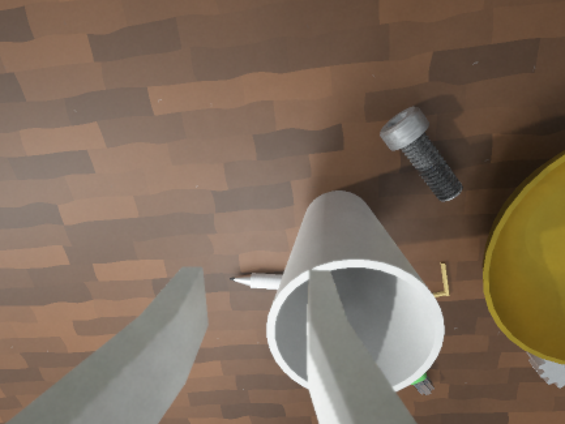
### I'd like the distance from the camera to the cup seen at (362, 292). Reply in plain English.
I'd say 18 centimetres.

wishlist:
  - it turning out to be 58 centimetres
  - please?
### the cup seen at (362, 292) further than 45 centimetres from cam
No

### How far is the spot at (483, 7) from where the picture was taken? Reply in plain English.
16 centimetres.

